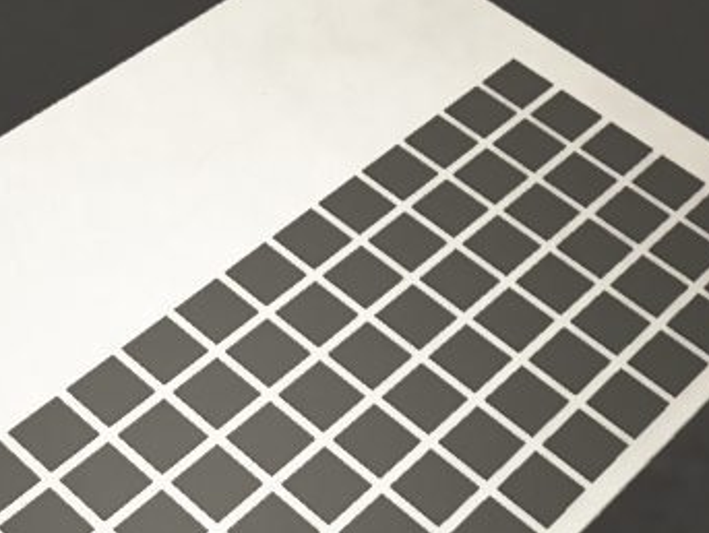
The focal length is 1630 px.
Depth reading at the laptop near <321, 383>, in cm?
42.3 cm
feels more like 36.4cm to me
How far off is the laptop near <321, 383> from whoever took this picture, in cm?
42.3 cm
